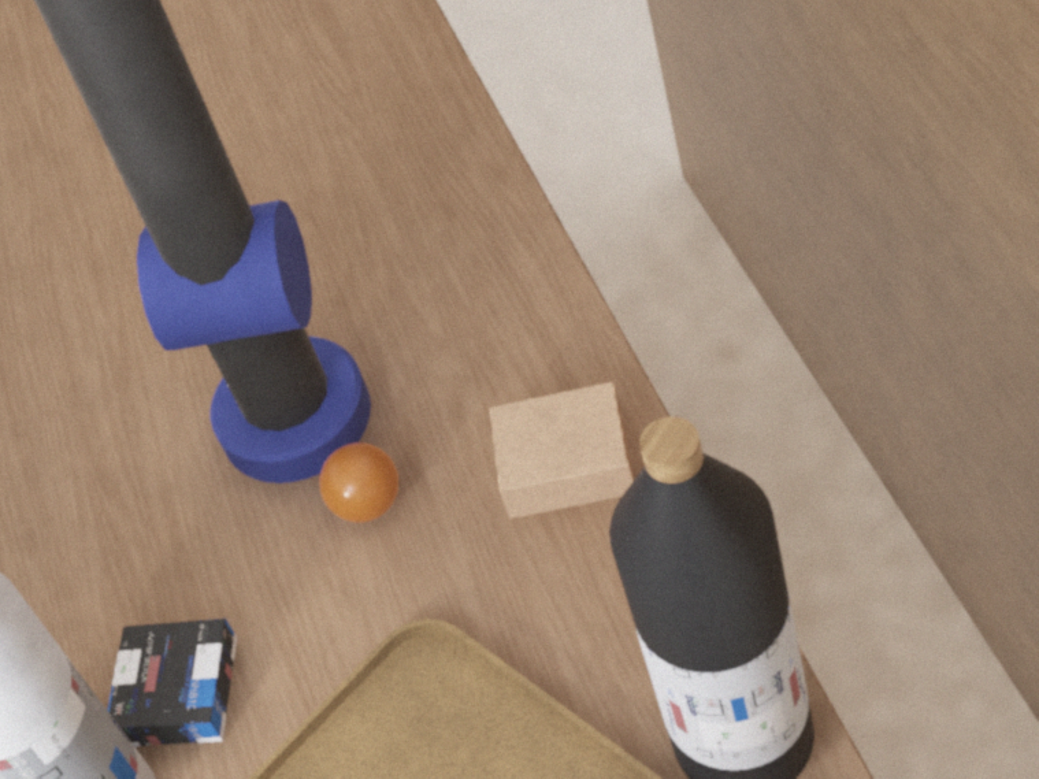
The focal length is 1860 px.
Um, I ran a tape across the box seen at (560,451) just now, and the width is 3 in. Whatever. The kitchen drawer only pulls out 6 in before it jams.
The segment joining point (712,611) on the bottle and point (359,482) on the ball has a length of 13 in.
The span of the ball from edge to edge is 2 in.
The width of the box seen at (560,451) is 3 in.
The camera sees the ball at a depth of 43 in.
